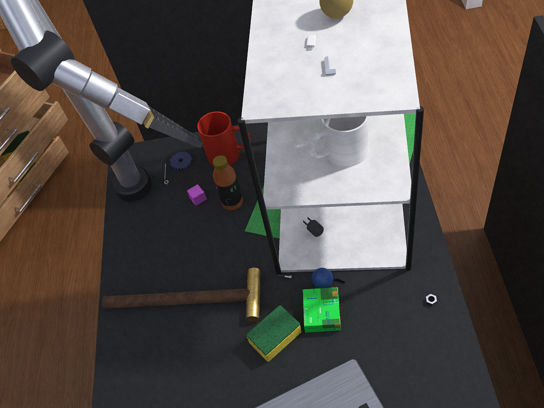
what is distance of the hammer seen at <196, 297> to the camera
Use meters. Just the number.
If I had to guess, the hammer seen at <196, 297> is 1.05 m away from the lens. 1.29
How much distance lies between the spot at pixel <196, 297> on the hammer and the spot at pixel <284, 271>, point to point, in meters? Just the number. 0.19
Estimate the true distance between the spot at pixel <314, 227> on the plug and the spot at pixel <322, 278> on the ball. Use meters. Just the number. 0.13
